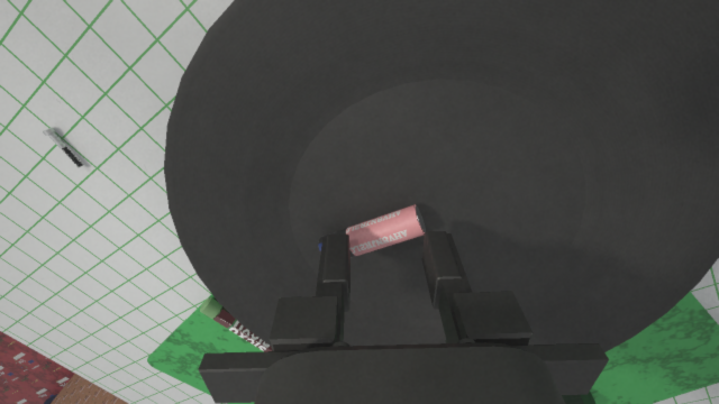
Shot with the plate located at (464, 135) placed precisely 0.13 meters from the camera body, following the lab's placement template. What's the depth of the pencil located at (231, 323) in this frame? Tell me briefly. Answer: It's 0.197 meters away.
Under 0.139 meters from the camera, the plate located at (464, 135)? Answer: yes
